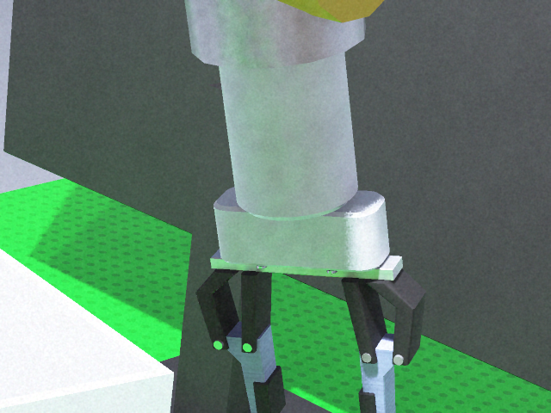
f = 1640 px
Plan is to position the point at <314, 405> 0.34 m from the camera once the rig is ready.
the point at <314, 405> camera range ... 1.33 m.
